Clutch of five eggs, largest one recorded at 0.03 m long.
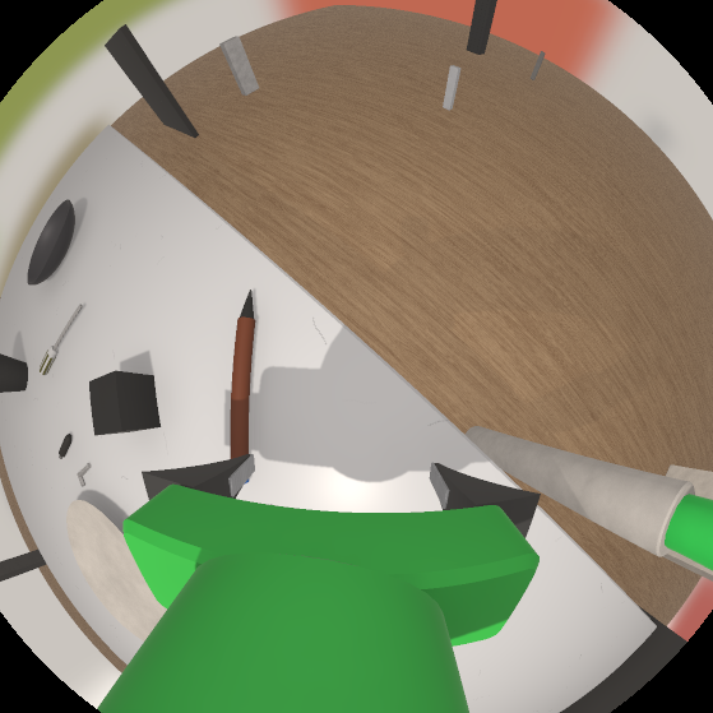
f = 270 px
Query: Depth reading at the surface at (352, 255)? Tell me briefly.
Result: The distance between the lens and the surface at (352, 255) is 0.95 m.
